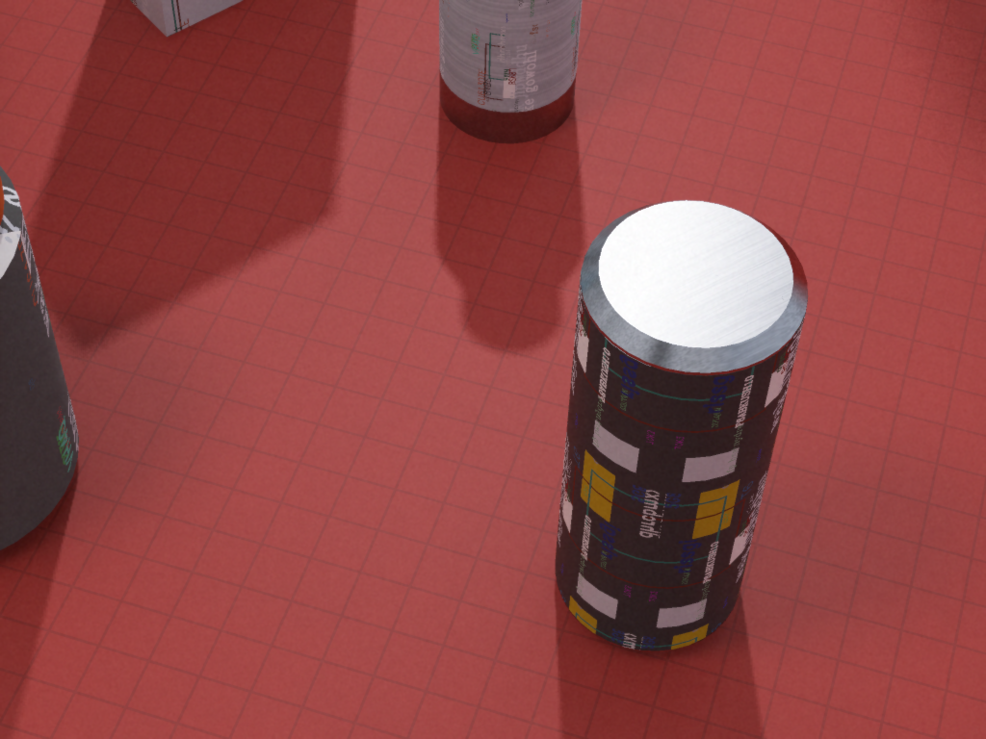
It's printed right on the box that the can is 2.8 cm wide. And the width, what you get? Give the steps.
True size = 2.8 cm (from the question)
No estimate is needed, so the answer is 2.8 cm.
